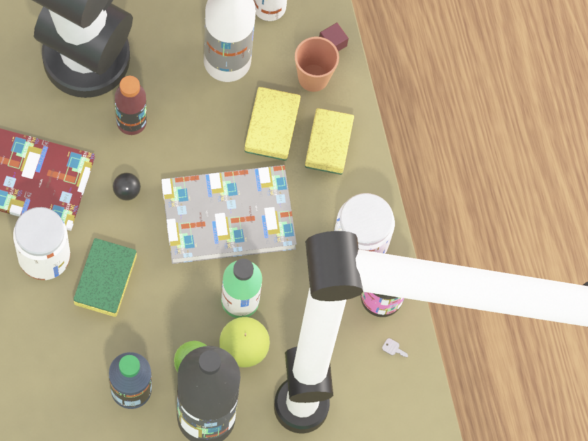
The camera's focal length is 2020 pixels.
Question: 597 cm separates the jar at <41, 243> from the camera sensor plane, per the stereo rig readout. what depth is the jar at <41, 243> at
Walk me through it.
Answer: Depth = 597.0 cm (as stated)
So the depth is 597.0 cm.
